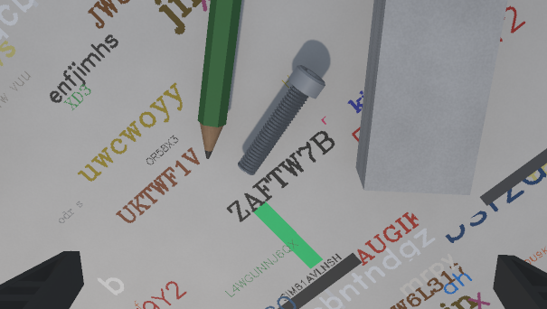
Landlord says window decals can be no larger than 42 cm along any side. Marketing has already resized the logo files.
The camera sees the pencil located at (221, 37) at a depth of 18.4 cm.
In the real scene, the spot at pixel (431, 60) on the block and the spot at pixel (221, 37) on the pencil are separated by 7 cm, point to point.
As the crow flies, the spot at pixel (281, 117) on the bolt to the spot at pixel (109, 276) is 10.4 cm.
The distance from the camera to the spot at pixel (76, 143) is 20.9 cm.
